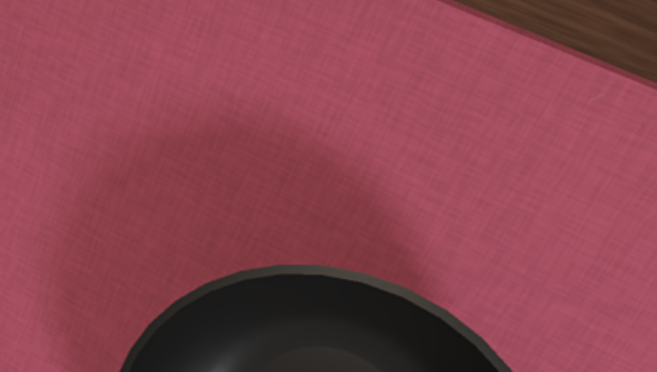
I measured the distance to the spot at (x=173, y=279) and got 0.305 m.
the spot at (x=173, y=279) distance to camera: 0.305 m
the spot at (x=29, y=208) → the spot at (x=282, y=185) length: 0.134 m
